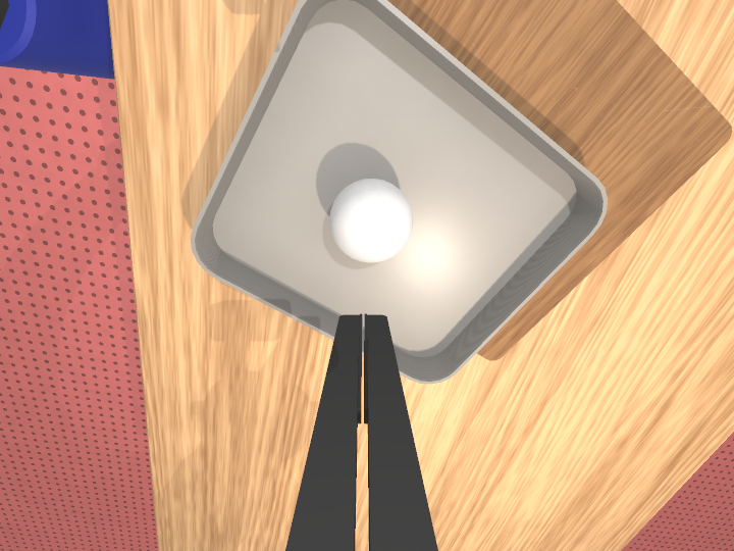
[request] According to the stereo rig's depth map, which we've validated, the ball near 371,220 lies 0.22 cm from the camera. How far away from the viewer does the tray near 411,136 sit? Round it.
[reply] About 0.26 metres from the camera.
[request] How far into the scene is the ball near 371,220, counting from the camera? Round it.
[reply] 0.22 cm can't be right. It looks like about 0.22 metres.
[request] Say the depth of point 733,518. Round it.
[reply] It's roughly 1.64 metres from the lens.
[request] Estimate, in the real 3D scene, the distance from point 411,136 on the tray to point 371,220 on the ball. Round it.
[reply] Roughly 0.08 metres in a straight line.
